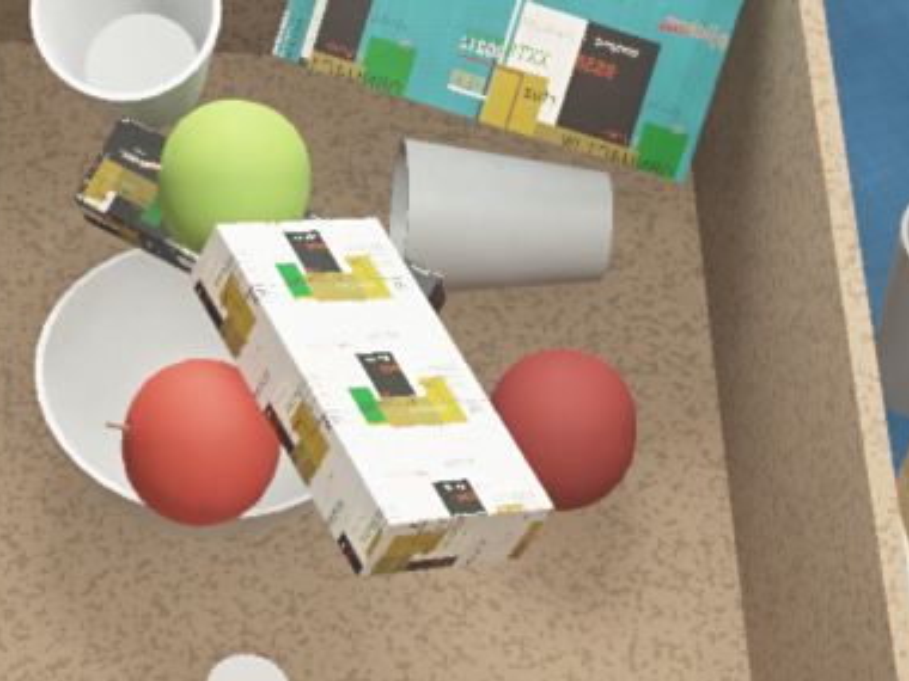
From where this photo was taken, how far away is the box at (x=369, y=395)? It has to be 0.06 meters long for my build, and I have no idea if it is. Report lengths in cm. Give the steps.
Physical size ≈ 18.6 cm
Edge pixels: (263, 222), (467, 562)
Apparent size = sqrt((467 - 263)^2 + (562 - 222)^2) = 397 px
Focal length ≈ 3240 px
Depth = focal length * physical size / apparent size = 3240 * 18.6 / 397 = 151.8 cm
